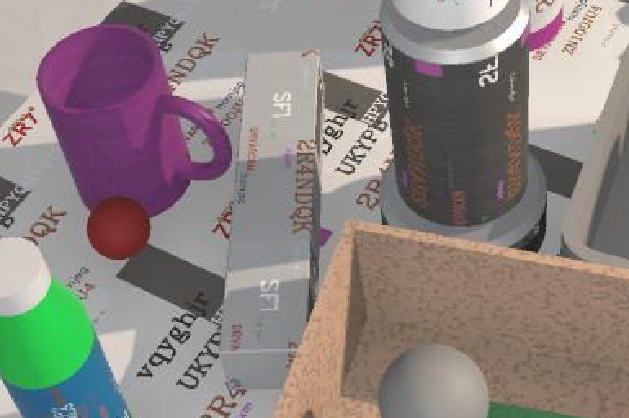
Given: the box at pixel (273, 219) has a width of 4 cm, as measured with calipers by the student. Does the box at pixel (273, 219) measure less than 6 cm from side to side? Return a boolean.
true
